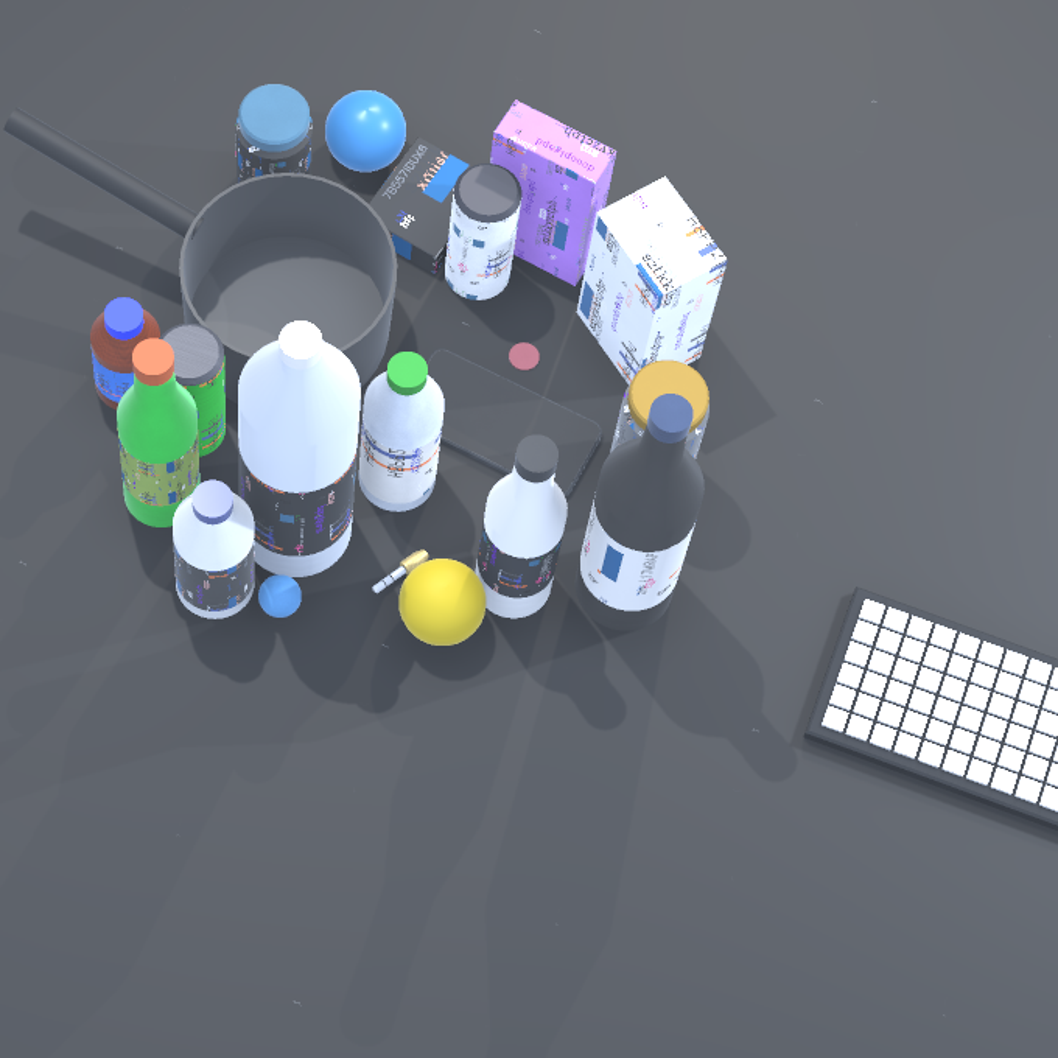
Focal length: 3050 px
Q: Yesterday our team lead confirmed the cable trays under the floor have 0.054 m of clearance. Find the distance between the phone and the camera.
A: About 2.42 m from the camera.
